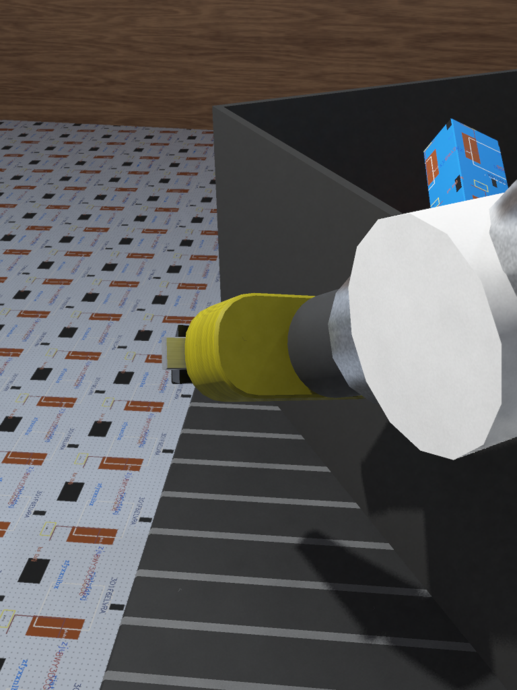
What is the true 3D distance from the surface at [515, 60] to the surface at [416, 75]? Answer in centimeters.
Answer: 40.9
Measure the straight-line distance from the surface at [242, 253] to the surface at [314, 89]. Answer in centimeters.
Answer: 306.4
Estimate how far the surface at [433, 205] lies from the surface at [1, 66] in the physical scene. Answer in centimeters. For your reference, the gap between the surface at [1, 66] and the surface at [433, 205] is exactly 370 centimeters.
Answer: 370
